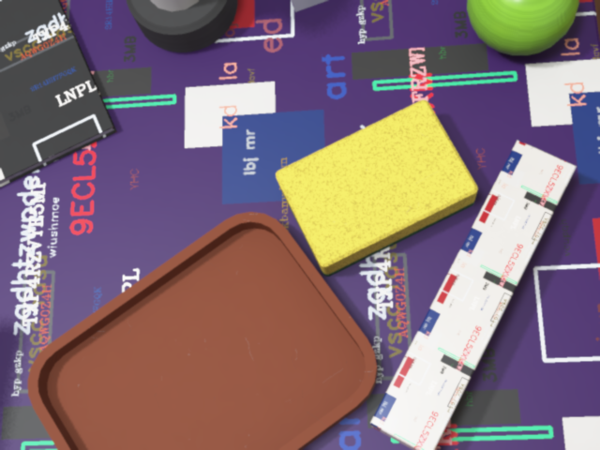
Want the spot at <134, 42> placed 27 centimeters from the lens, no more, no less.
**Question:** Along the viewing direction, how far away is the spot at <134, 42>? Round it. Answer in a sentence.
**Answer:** It's about 66 centimeters away.

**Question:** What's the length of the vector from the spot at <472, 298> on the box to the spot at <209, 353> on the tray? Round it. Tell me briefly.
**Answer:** About 17 centimeters, straight-line.

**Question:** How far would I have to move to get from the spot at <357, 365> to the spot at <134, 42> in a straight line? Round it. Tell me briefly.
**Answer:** ~29 centimeters

